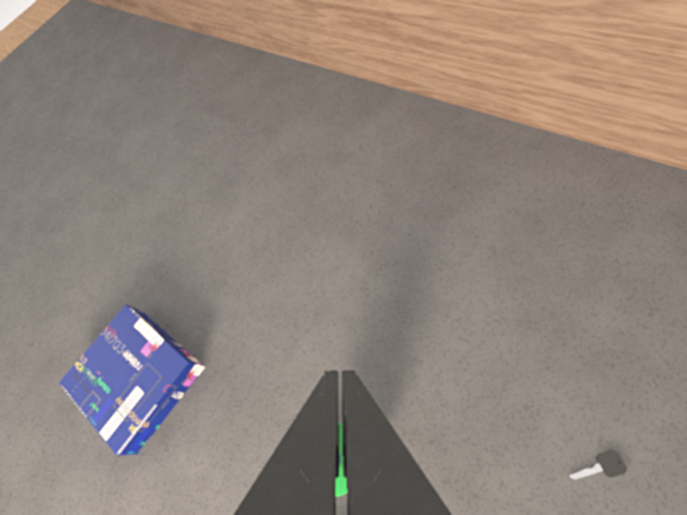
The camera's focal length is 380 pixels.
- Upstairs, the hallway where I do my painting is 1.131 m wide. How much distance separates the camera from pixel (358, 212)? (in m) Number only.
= 0.548
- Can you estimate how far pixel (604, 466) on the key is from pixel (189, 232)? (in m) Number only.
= 0.598
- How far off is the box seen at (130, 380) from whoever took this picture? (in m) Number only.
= 0.479
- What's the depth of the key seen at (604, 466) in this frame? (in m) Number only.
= 0.356
